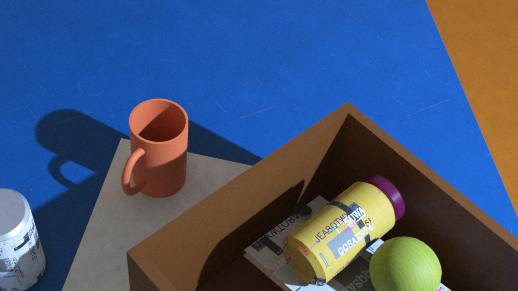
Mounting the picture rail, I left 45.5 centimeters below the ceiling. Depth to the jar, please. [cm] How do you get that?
True span: about 13.5 cm
Opposite edges: (292, 270), (396, 188)
Span in pixels = sqrt((396 - 292)^2 + (270 - 188)^2) = 132 px
Focal length: about 670 px
Distance = focal length * true span / span in pixels = 670 * 13.5 / 132 = 68.5 cm
